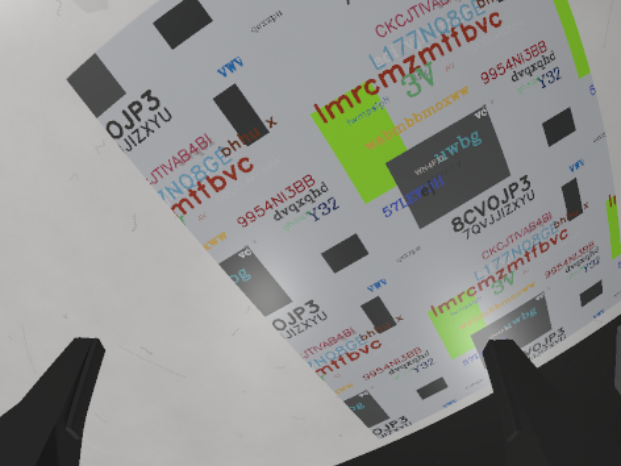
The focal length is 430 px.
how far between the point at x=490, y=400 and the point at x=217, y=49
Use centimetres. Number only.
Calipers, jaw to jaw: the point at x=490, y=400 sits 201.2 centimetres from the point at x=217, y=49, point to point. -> 201.2
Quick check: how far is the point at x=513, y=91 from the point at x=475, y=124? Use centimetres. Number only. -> 2.5
